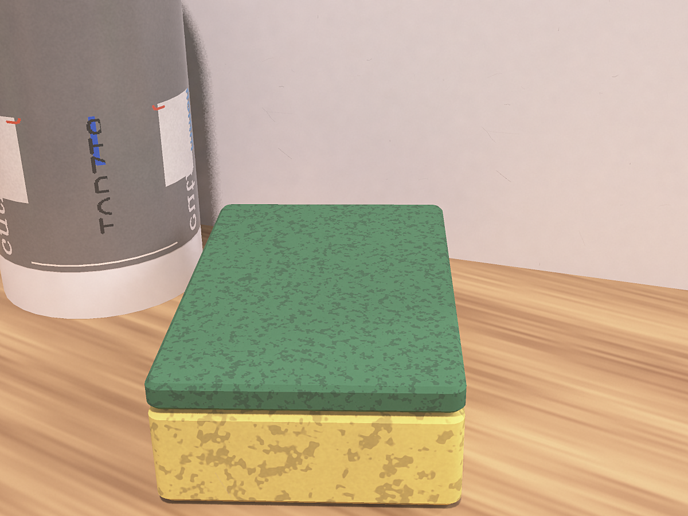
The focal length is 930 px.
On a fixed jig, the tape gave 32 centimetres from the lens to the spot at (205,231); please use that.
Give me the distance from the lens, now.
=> Depth: 32 centimetres.
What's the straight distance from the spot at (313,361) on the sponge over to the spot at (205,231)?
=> 14.4 centimetres
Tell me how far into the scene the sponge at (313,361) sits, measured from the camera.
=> 18.5 centimetres.
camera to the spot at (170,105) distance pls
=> It's 25.6 centimetres away.
